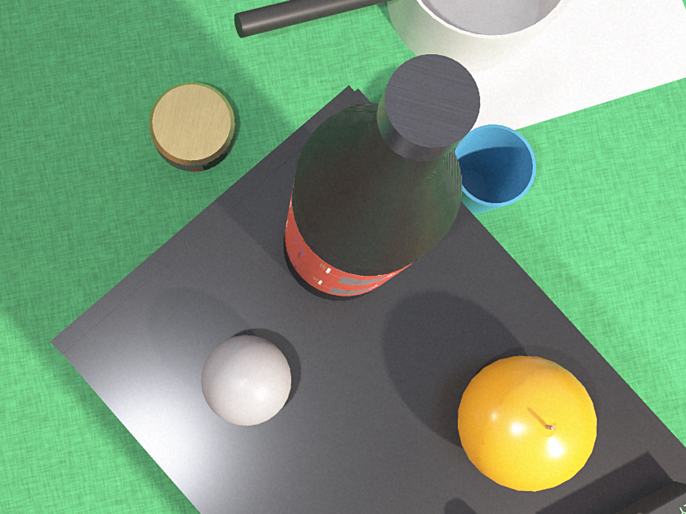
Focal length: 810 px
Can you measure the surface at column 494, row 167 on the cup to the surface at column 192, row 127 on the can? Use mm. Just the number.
302
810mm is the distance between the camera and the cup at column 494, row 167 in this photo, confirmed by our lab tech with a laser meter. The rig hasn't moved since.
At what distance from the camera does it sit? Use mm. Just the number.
810
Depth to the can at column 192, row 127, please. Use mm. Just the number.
788
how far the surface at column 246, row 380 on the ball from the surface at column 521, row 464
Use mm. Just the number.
166
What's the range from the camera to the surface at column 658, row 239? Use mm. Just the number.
856
